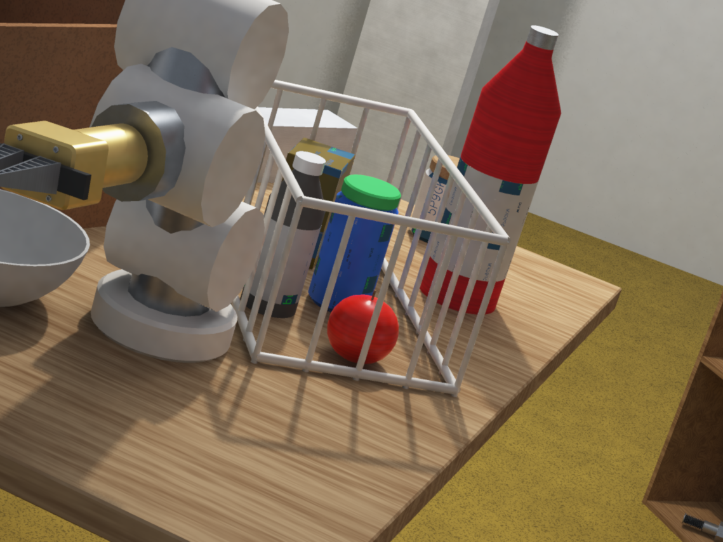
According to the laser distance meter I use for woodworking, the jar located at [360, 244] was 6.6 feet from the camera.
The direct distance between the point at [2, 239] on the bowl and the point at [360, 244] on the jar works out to 1.3 feet.
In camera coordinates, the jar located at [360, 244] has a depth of 6.6 feet.
